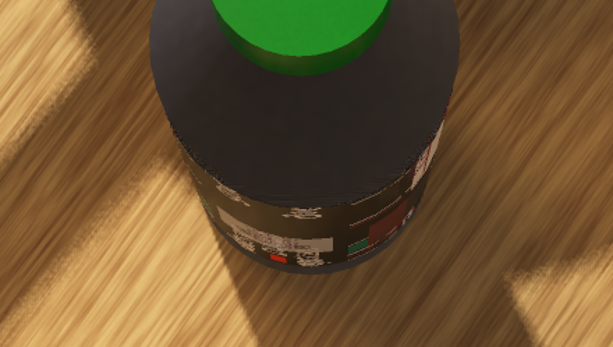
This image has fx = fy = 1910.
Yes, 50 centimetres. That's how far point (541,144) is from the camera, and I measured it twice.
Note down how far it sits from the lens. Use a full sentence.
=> In camera coordinates, point (541,144) has a depth of 50 centimetres.
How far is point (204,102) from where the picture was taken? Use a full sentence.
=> Measured from the camera, point (204,102) is 36.6 centimetres away.
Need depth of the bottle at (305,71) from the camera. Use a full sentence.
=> Relative to the camera, the bottle at (305,71) sits at a depth of 33.7 centimetres.
